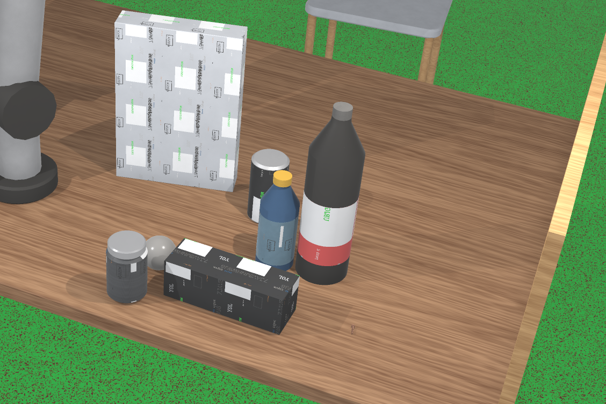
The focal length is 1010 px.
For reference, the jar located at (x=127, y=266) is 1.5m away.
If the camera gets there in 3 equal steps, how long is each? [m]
It works out to 0.5m.
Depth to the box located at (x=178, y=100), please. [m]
It's 1.73m away.
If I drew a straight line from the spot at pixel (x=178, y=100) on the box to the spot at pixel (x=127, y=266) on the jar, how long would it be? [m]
0.36m
